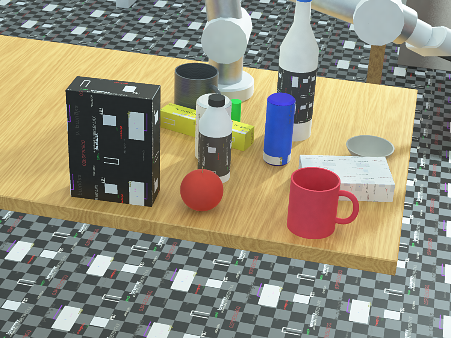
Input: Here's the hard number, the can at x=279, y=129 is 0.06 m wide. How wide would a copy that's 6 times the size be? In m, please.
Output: That would be 0.36 m.
